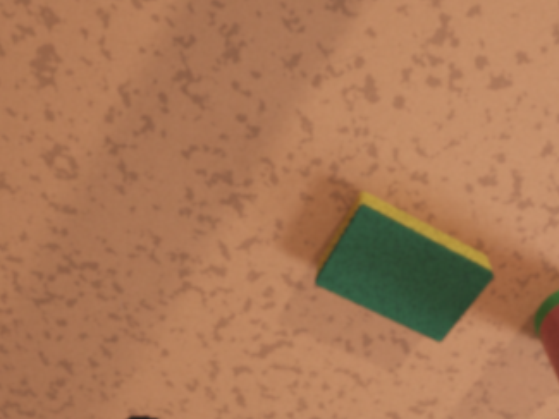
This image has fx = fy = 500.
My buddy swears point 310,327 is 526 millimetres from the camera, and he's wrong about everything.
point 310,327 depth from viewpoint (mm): 395
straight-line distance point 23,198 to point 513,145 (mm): 337
